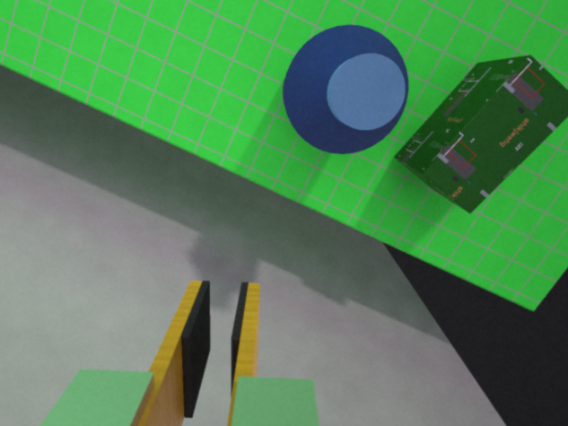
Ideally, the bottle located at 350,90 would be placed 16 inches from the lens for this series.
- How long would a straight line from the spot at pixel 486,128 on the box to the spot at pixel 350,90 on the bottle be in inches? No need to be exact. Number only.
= 6
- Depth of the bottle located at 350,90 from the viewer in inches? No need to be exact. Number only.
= 6
